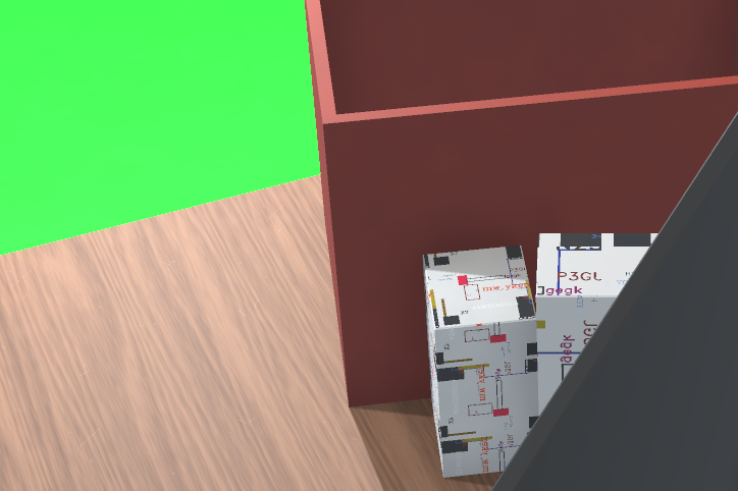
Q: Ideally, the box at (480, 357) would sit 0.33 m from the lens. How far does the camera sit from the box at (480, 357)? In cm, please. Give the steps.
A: True span ≈ 13.9 cm
Edge pixels: (476, 250), (490, 471)
Span in the image = √((490 - 476)² + (471 - 250)²) = 221 px
Focal length ≈ 2310 px
Distance = focal length × true span / span in the image = 2310 × 13.9 / 221 = 145.3 cm
